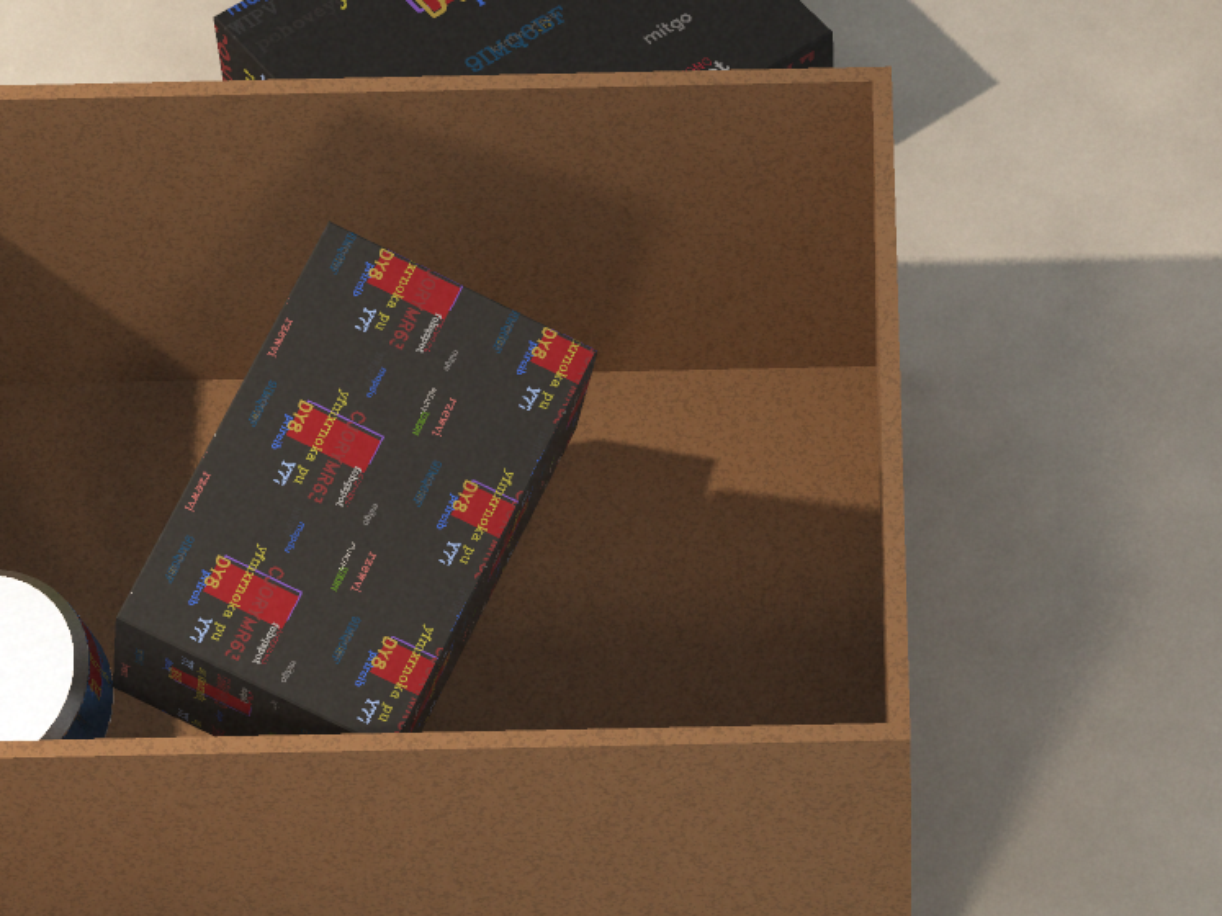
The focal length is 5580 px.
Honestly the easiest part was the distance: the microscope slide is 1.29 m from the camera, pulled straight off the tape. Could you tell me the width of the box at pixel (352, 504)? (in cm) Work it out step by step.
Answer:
Depth ≈ 191.9 cm
Opposite edges: (210, 444), (493, 589)
Apparent size = √((493 − 210)² + (589 − 444)²) = 318 px
Real size = depth × apparent size ÷ focal length = 191.9 × 318 ÷ 5580 = 10.9 cm
